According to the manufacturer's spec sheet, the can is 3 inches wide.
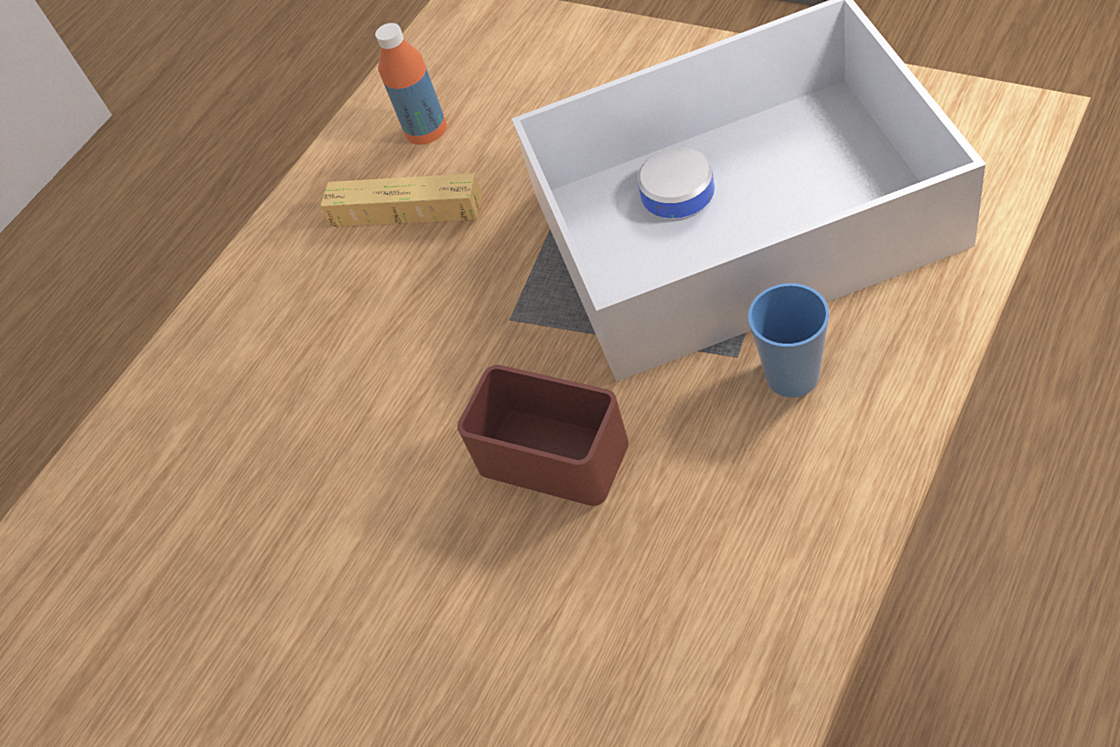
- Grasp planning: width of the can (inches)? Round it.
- 3 inches
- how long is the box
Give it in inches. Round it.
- around 7 inches
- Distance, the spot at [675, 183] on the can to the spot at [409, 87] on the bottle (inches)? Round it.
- around 13 inches
